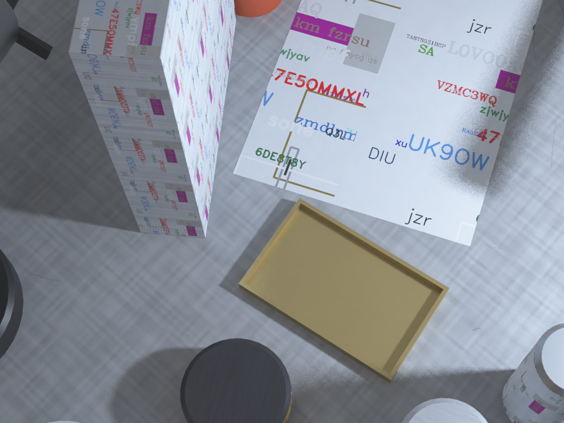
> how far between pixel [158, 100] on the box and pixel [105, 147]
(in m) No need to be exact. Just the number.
0.27
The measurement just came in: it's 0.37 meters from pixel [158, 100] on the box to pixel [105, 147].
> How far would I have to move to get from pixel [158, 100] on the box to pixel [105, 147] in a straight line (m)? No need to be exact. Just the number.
0.37
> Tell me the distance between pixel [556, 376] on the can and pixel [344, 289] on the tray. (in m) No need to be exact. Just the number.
0.3
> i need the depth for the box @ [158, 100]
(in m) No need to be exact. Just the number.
0.91
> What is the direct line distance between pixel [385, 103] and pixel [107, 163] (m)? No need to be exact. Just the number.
0.34
